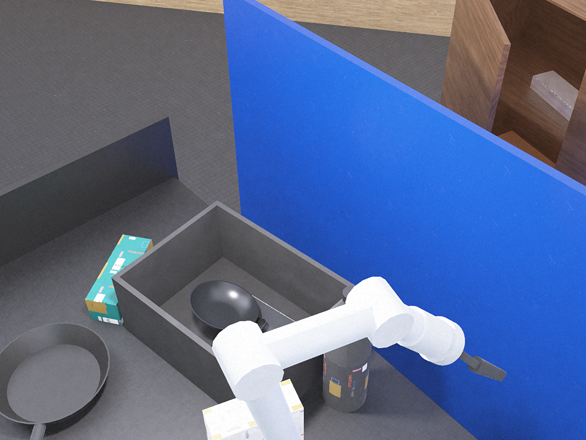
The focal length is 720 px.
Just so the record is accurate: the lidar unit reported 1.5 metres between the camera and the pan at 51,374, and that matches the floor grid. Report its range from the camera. 1.5 metres
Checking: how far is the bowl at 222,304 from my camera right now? 1.6 metres
